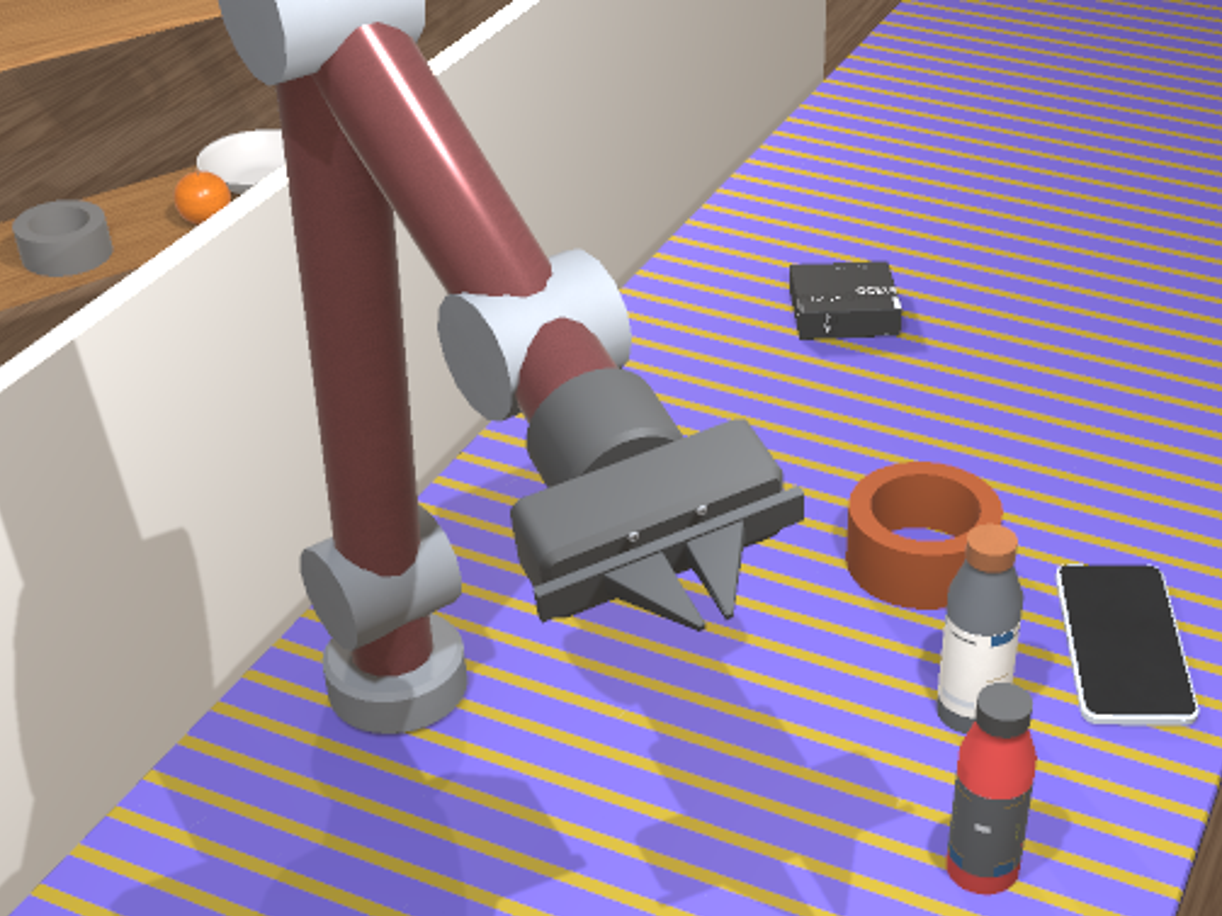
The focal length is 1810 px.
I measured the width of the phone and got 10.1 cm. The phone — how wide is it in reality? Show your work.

True span ≈ 10.1 cm (given)
No estimate is needed, so the answer is 10.1 cm.
